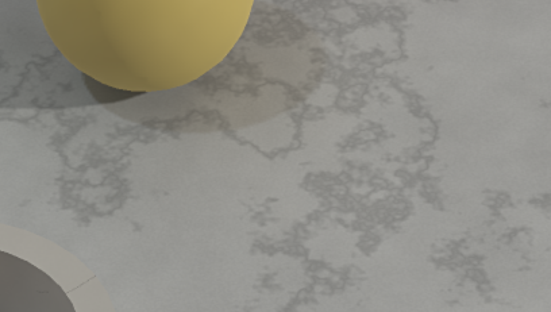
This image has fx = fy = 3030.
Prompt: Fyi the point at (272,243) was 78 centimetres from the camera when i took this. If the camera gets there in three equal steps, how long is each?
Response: That would be 26 centimetres.

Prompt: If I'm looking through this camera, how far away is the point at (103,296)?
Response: The camera is 73.2 centimetres from the point at (103,296).

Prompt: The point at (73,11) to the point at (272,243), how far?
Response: 8.1 centimetres

